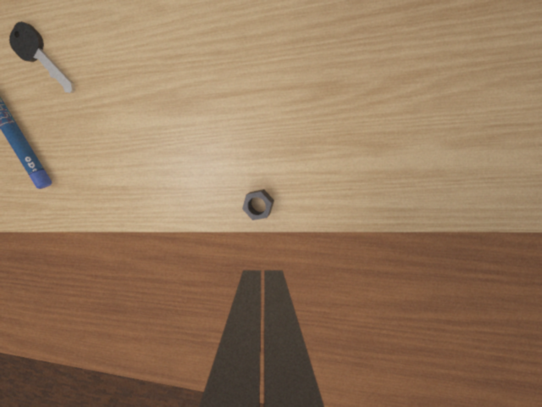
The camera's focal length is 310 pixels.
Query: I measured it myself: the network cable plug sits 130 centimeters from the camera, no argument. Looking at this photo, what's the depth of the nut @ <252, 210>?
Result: Somewhere near 18.8 centimeters.
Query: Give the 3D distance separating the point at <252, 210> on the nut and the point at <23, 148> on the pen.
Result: It's about 16.4 centimeters.
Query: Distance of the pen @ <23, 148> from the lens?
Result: It's about 21.1 centimeters away.
